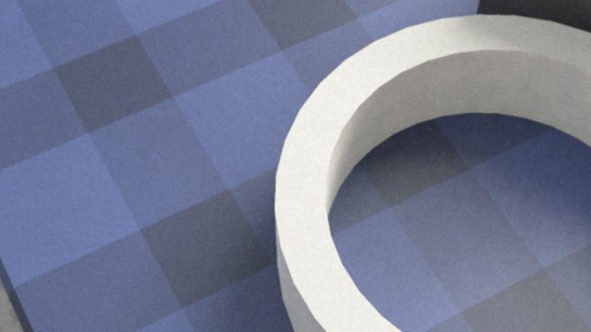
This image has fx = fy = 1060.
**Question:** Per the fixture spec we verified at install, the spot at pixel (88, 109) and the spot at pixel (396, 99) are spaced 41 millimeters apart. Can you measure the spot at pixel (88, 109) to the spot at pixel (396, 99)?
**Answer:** 41 millimeters

